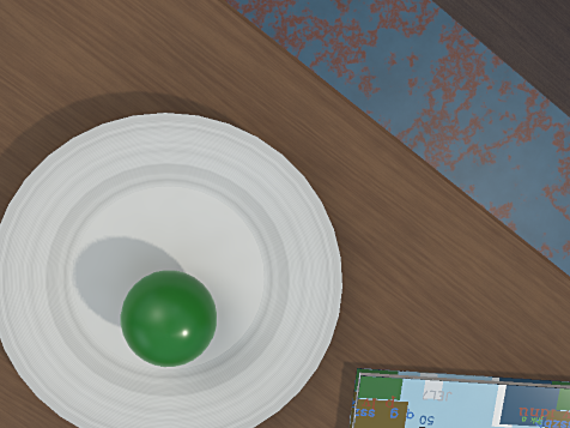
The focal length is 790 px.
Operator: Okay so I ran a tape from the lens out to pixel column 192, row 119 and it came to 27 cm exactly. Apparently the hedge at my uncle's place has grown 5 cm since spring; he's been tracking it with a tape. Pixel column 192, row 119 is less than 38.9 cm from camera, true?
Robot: Yes.
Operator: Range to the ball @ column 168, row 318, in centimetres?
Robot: 26.1
